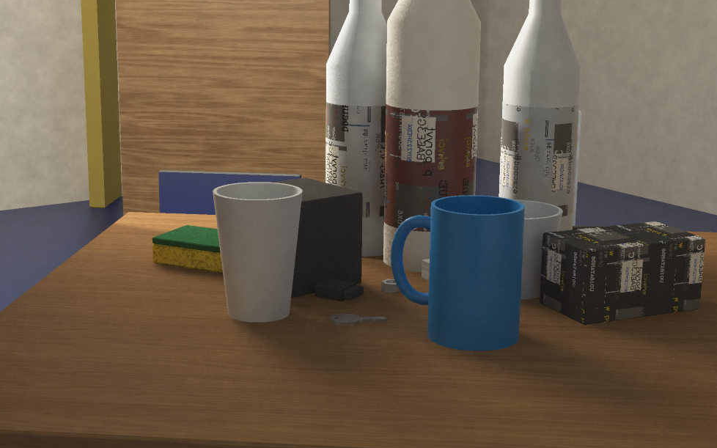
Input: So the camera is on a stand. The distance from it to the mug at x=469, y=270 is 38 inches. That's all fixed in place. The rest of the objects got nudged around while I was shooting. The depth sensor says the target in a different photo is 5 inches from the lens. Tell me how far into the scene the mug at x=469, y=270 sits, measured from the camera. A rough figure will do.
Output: Based on your figure, 38 inches.
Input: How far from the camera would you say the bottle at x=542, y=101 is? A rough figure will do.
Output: That's 48 inches.
